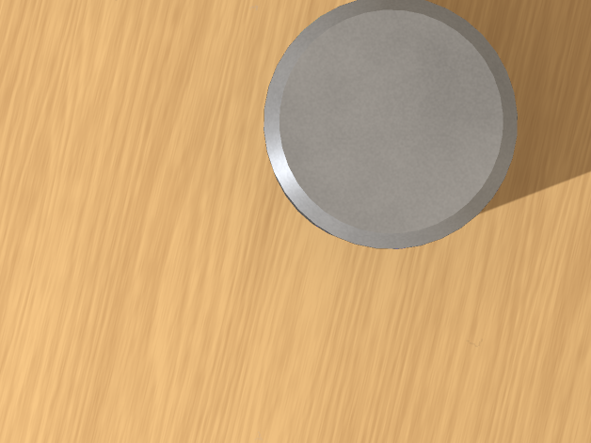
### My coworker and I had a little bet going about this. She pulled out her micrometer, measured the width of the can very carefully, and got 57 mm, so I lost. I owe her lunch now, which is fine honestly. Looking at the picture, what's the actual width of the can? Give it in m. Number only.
0.057

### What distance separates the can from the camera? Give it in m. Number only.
0.643

